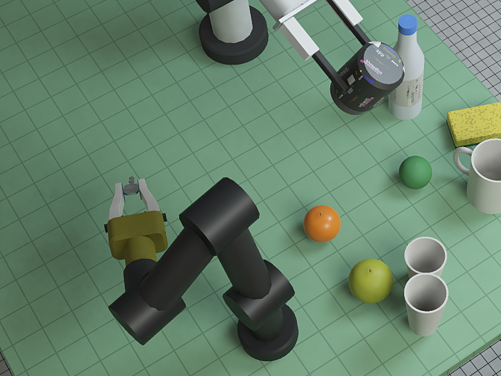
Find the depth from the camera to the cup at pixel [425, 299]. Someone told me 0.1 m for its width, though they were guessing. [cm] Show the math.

Real span ~ 6.0 cm
Edges: (406, 304), (445, 304)
Span in pixels = 445 - 406 = 39 px
Focal length ~ 960 px
Distance = focal length * real span / span in pixels = 960 * 6.0 / 39 = 147.7 cm
